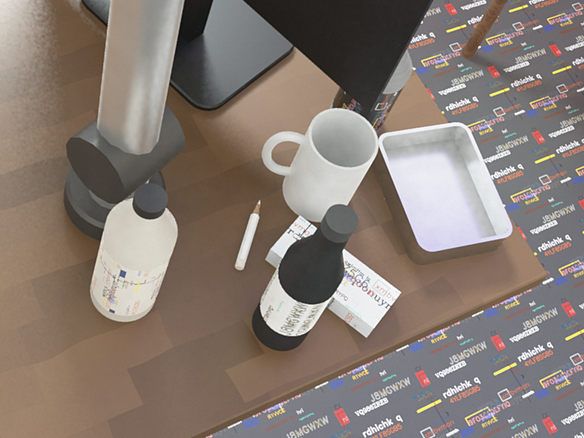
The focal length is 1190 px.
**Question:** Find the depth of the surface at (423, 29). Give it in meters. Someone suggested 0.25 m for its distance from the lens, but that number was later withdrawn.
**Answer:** 2.695 m

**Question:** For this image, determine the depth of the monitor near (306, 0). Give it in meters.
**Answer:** 1.233 m

